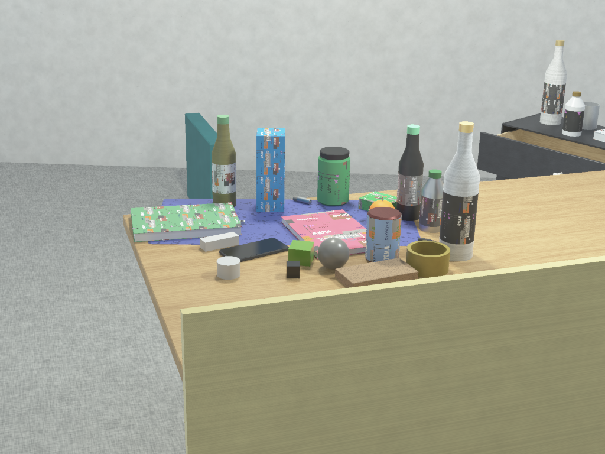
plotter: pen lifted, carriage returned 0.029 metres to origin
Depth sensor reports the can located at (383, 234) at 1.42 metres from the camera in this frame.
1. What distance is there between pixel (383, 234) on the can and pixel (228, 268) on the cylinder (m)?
Approx. 0.25 metres.
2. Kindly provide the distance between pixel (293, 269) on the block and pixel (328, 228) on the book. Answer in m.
Approx. 0.2 metres.
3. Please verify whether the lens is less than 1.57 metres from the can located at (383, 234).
Yes.
